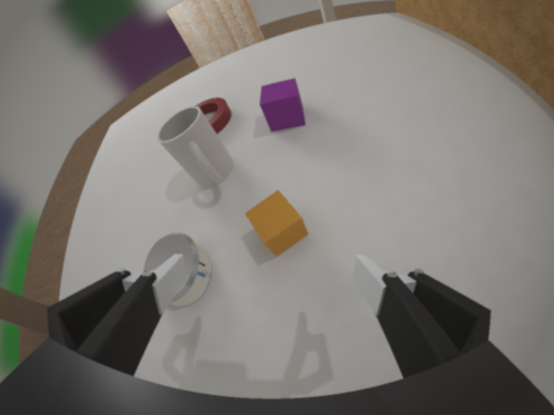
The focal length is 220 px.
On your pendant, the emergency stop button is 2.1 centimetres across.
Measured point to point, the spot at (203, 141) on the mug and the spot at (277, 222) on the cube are 13.8 centimetres apart.
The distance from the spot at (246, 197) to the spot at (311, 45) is 47.6 centimetres.
